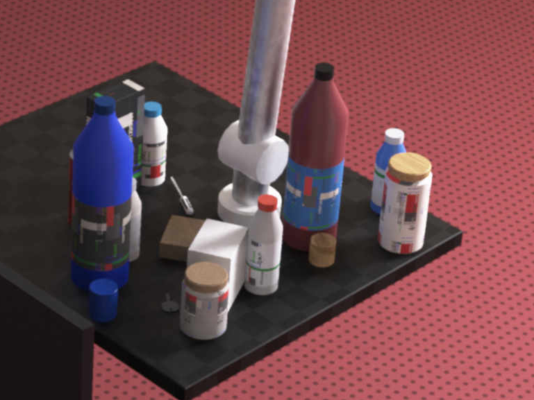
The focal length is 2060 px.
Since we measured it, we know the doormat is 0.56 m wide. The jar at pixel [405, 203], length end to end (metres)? 0.16 m.
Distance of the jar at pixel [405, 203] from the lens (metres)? 3.23 m.
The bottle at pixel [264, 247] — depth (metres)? 3.11 m.
